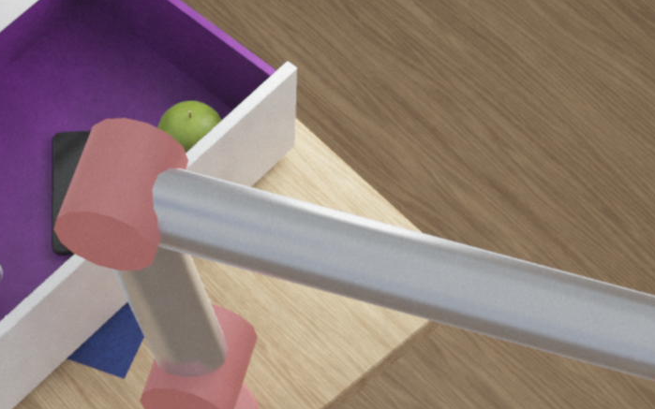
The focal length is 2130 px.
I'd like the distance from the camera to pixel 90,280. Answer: 1.98 m
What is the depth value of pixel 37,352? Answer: 1.98 m
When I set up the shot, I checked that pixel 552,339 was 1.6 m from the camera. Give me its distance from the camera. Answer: 1.6 m
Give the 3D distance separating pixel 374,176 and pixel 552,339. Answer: 1.25 m
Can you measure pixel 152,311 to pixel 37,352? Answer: 0.24 m
